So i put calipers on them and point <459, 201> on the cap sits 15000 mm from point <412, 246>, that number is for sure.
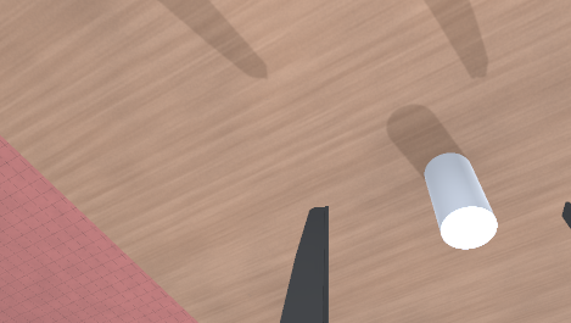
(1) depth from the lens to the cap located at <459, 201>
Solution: Around 130 mm.
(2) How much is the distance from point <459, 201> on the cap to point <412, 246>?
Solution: Roughly 52 mm. The 15000 mm figure must have the wrong number or unit.
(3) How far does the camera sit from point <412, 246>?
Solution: 177 mm, roughly.
